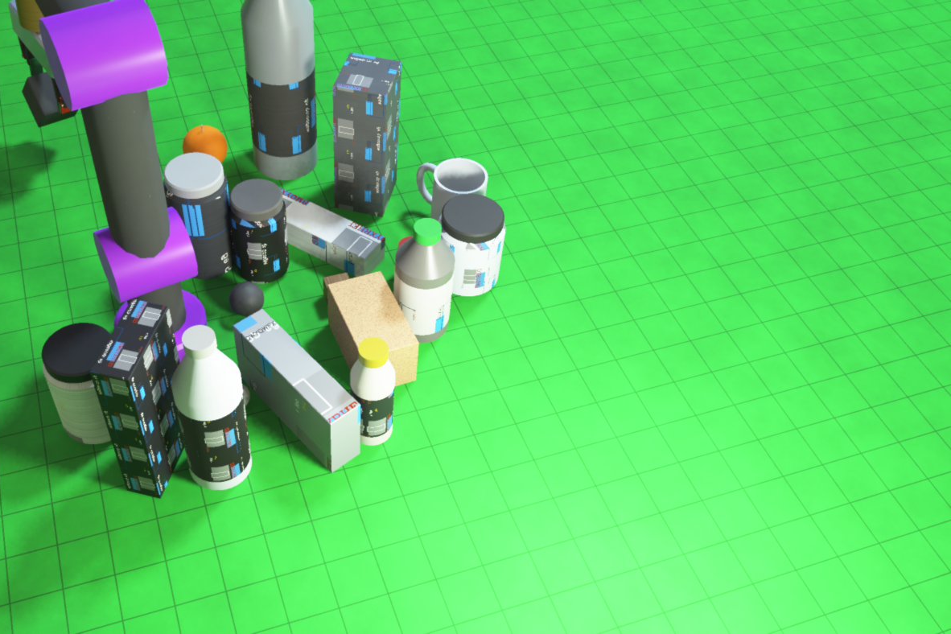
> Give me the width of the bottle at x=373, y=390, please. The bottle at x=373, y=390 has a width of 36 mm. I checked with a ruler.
36 mm wide.
